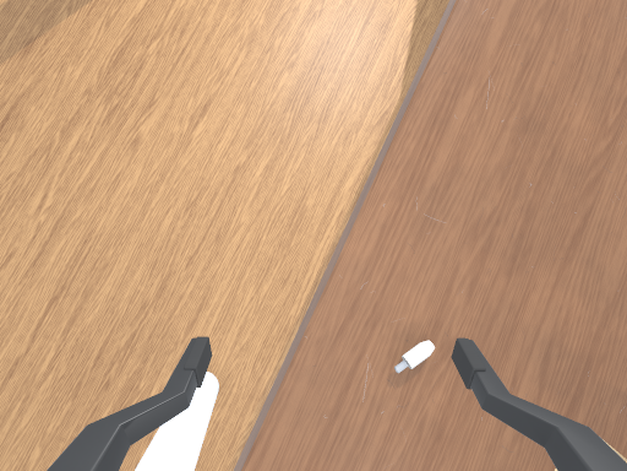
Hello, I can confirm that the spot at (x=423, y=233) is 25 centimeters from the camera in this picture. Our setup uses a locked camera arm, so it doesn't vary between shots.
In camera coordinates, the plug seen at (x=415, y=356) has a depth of 23.2 centimeters.
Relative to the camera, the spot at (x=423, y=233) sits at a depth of 25 centimeters.
